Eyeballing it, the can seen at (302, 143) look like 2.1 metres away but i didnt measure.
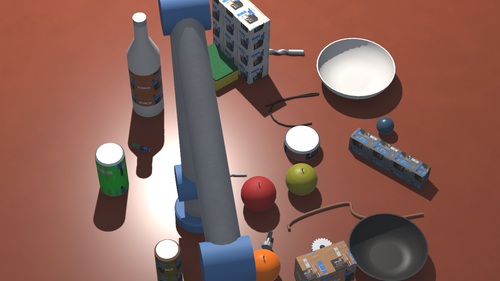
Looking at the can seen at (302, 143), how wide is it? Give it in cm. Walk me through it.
Distance ≈ 233.0 cm
Edge pixels: (284, 141), (319, 144)
Size in pixels = √((319 - 284)² + (144 - 141)²) = 35 px
Focal length ≈ 1000 px
True size = distance · size in pixels / focal length = 233.0 · 35 / 1000 = 8.2 cm
